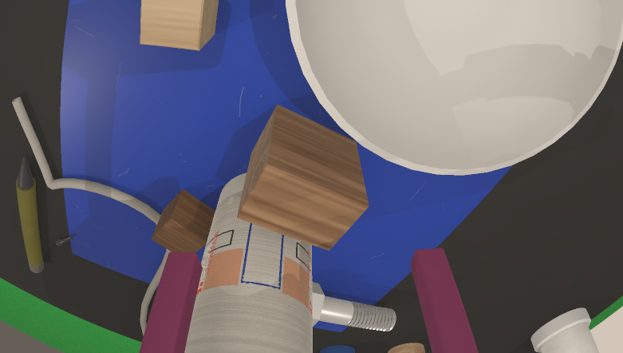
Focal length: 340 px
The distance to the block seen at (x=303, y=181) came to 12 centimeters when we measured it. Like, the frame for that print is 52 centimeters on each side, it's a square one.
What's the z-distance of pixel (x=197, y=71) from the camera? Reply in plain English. It's 14 centimeters away.
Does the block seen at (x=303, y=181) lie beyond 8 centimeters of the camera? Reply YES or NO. YES.
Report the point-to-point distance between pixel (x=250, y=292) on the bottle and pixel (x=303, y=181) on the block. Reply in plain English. I get 5 centimeters.
